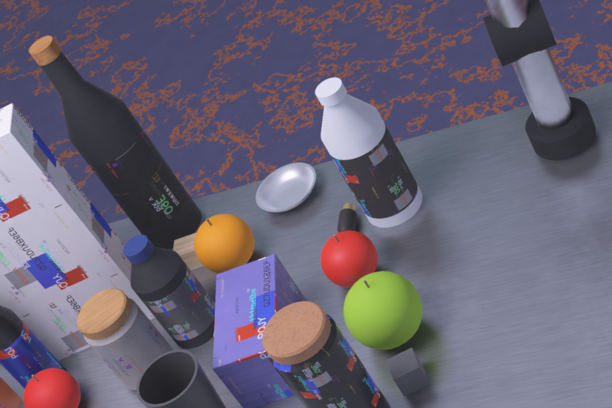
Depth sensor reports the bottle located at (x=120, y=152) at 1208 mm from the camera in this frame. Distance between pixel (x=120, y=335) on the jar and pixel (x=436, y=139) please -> 371 mm.
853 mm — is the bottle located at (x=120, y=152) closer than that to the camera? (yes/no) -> No.
